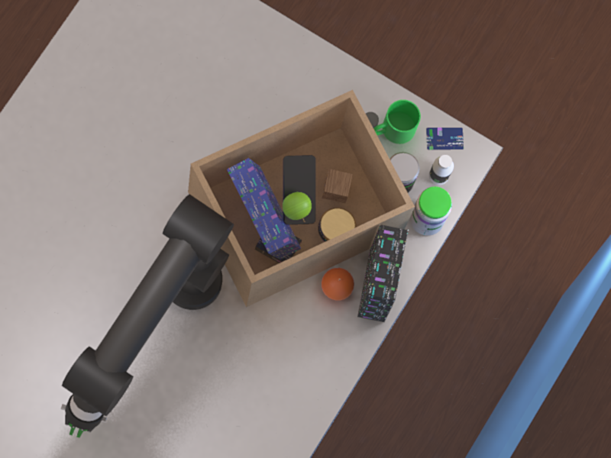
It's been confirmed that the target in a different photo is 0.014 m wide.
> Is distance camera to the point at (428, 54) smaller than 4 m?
no
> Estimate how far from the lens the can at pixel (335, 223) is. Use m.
roughly 5 m
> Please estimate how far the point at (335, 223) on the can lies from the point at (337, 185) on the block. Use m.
roughly 0.09 m
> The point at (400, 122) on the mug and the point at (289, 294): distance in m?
roughly 0.49 m
